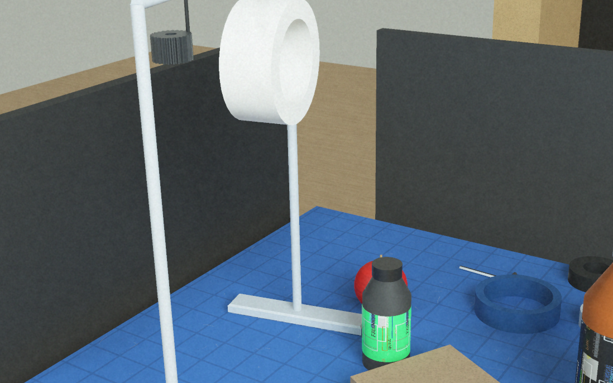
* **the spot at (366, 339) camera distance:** 89 cm
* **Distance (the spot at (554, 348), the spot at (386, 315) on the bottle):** 20 cm
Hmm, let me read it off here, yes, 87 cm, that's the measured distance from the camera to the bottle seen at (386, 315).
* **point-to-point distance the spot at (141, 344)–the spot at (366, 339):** 25 cm
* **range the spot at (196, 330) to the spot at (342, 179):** 314 cm
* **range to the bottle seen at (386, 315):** 87 cm
